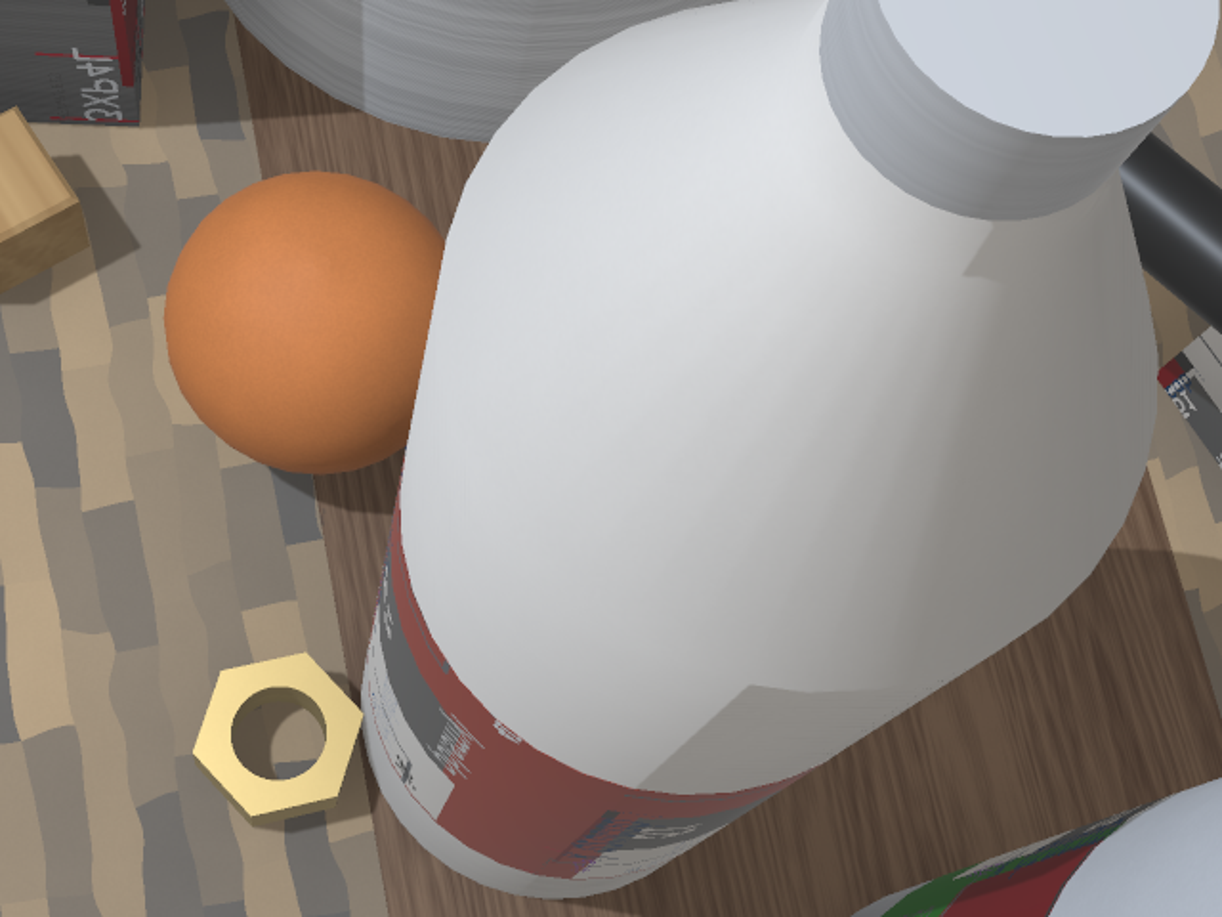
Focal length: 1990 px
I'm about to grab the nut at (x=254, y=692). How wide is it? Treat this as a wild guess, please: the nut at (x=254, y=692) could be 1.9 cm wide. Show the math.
Depth ≈ 42.5 cm
Edge pixels: (207, 716), (348, 763)
Span in pixels = sqrt((348 - 207)^2 + (763 - 716)^2) = 149 px
True span = depth * span in pixels / focal length = 42.5 * 149 / 1990 = 3.2 cm
